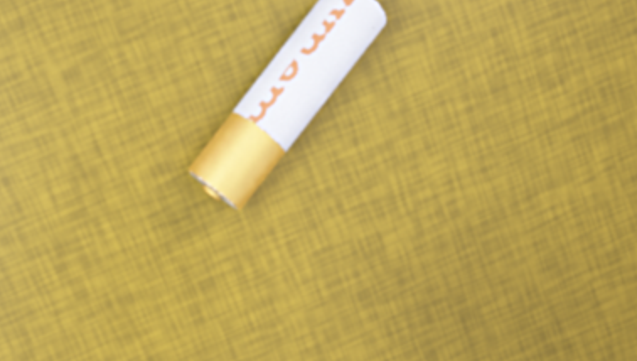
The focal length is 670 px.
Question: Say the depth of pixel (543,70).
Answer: 22.4 centimeters

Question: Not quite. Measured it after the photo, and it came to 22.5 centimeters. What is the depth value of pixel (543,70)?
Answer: 22.5 centimeters

